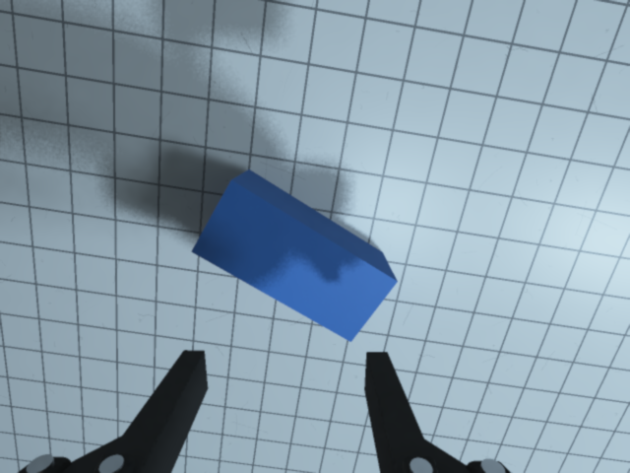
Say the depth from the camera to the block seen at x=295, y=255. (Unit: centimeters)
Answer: 17.5 cm.
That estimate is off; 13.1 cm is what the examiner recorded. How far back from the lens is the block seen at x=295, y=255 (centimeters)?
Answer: 13.1 cm.
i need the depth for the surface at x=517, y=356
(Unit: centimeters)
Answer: 18.1 cm.
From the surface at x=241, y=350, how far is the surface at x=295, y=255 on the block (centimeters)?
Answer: 7.9 cm.
